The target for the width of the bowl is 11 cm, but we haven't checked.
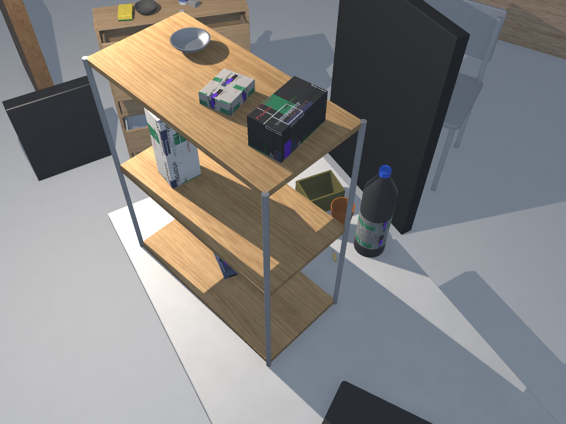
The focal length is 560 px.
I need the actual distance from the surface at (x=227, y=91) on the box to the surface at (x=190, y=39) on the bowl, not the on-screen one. Approximately 21.7 cm.
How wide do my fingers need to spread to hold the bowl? Looks like 8.1 cm.
